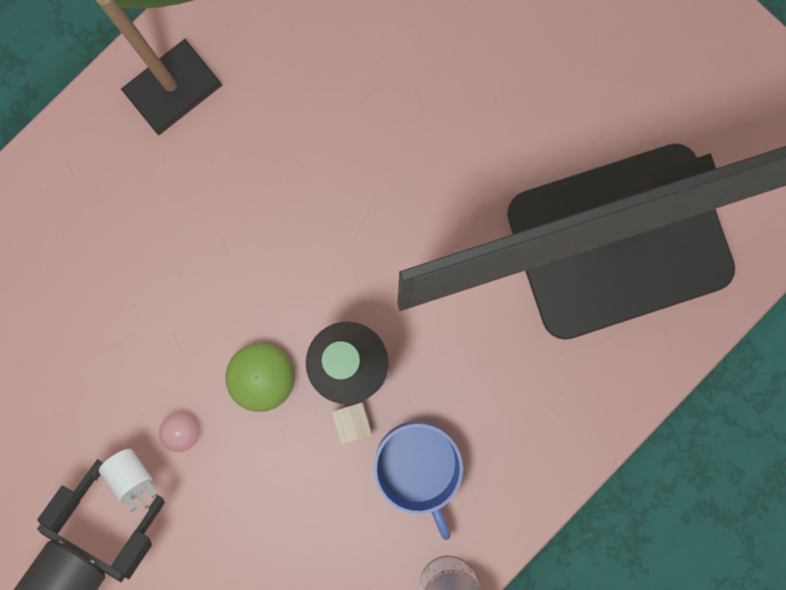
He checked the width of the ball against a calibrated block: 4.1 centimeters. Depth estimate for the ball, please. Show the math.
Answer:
Physical span = 4.1 cm, as given
Endpoints: (159, 432), (199, 432)
Span in pixels = 199 - 159 = 40 px
Focal length: about 1050 px
Distance from the camera = focal length * physical span / span in pixels = 1050 * 4.1 / 40 = 107.6 cm
